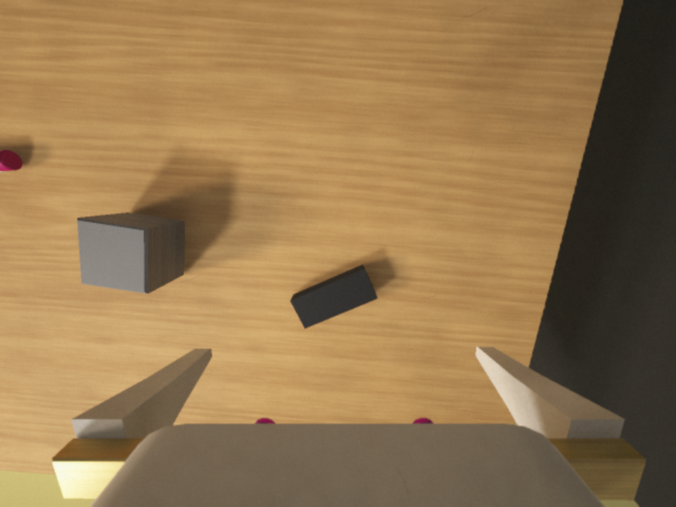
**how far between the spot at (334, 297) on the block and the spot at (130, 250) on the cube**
~14.5 centimeters

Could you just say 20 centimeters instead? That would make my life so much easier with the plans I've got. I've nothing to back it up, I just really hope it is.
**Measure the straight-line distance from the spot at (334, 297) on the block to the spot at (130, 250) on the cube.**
~14.5 centimeters

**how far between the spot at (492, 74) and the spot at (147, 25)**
~24.7 centimeters

